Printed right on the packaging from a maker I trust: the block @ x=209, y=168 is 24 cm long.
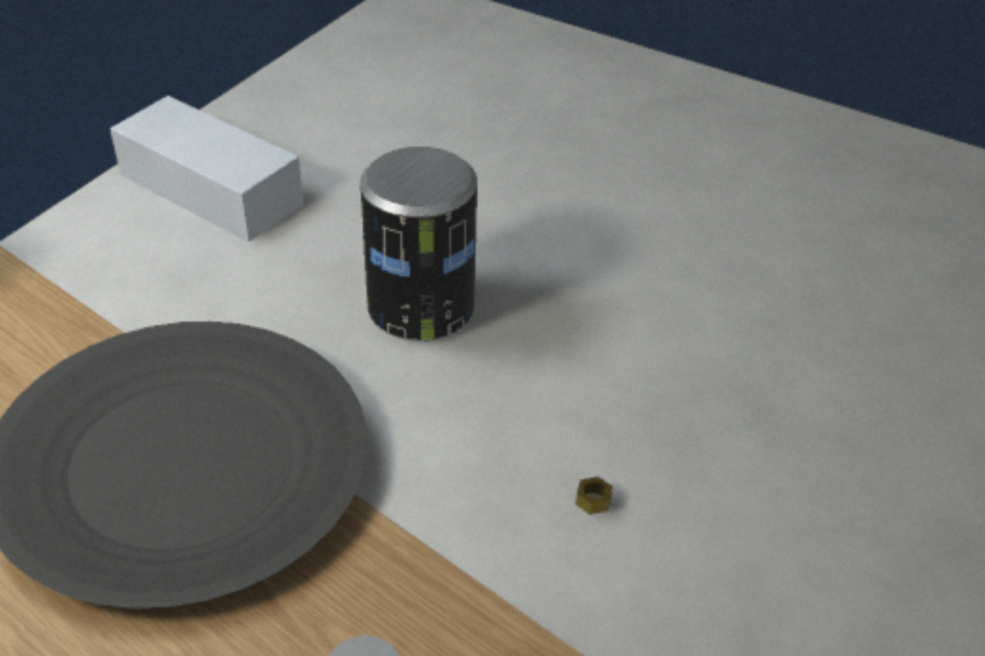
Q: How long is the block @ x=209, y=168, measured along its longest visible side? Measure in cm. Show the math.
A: Actual span = 24.0 cm (your figure)
There's nothing to calculate: the length is 24.0 cm.
